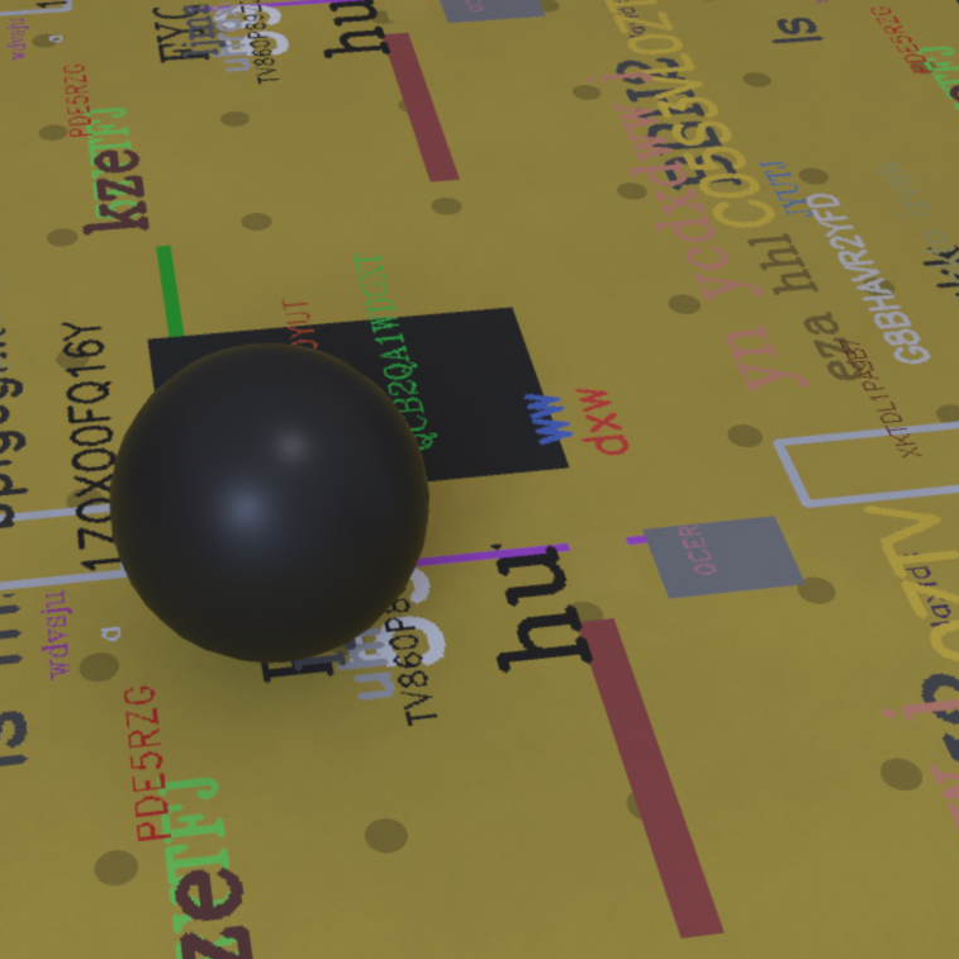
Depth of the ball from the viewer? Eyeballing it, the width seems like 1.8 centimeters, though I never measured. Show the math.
Real size ≈ 4.1 cm
Opposite edges: (110, 503), (428, 503)
Size in the image = 428 - 110 = 318 px
Focal length ≈ 1990 px
Distance from the camera = focal length · real size / size in the image = 1990 · 4.1 / 318 = 25.7 cm
